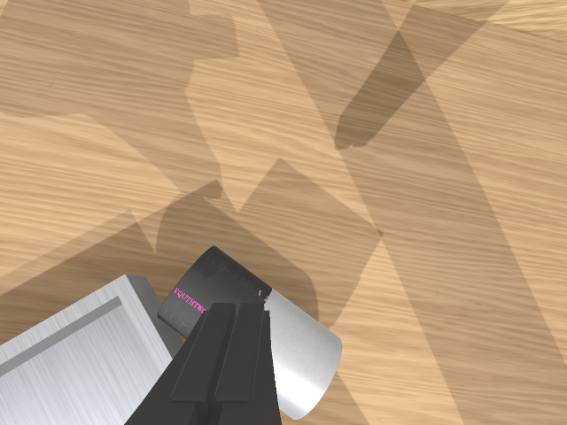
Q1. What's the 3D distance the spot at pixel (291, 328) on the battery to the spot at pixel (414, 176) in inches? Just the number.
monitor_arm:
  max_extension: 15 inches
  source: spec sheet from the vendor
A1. 4.1

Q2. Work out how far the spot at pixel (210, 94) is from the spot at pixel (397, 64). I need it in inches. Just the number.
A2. 4.2

